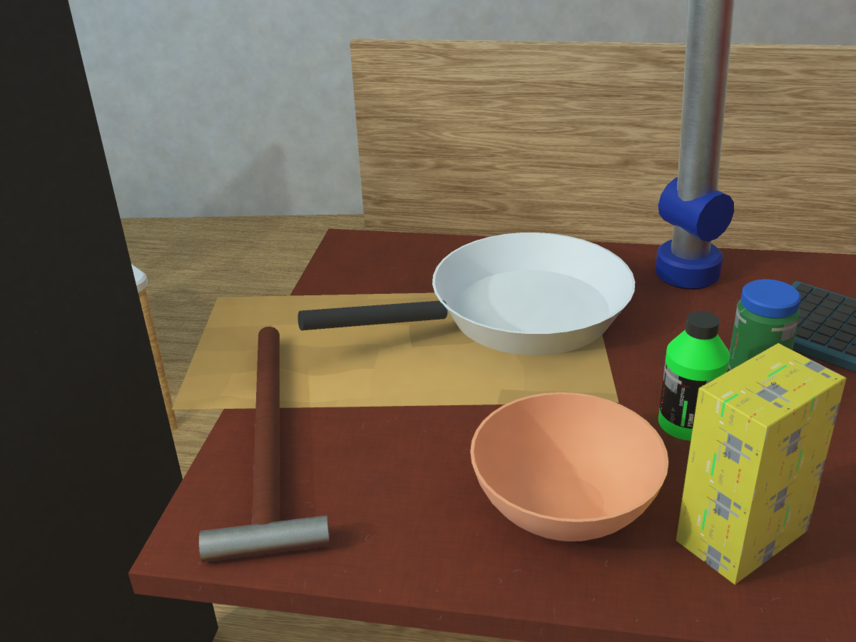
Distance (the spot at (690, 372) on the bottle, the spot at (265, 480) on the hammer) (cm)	41.1
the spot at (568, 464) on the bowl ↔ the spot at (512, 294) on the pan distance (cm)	32.2
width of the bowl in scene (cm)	16.8
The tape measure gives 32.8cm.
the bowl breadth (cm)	32.8
